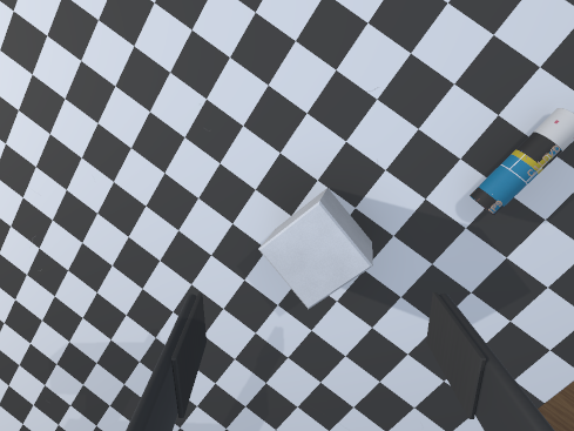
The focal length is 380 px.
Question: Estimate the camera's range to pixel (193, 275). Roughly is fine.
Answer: 30 cm.

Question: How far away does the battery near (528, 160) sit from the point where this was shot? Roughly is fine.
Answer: 22 cm.

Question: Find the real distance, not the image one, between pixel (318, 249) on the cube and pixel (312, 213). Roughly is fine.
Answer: 2 cm.

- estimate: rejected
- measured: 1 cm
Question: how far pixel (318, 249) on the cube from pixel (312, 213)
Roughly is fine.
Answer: 1 cm.

